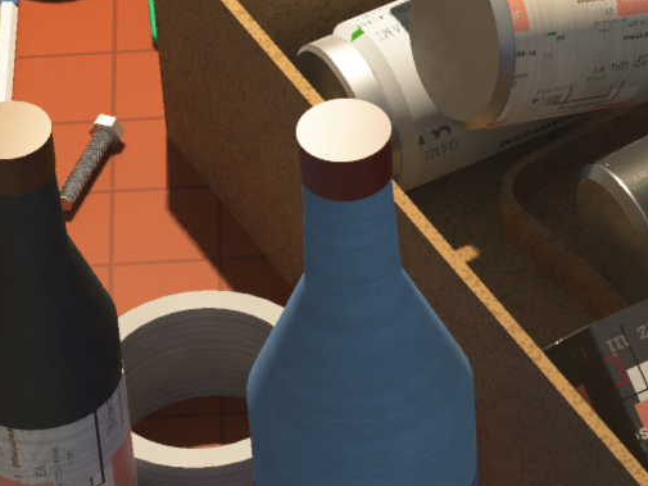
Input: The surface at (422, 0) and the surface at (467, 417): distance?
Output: 31 centimetres
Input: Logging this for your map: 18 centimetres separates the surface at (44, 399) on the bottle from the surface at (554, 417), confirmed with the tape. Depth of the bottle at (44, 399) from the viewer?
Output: 152 centimetres
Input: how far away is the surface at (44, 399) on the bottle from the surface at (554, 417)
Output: 18 centimetres
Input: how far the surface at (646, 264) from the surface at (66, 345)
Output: 26 centimetres
